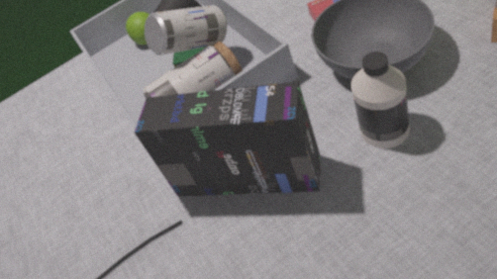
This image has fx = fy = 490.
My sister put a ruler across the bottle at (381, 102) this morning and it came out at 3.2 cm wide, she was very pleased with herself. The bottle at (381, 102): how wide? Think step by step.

True size = 3.2 cm, as given
No estimate is needed, so the answer is 3.2 cm.
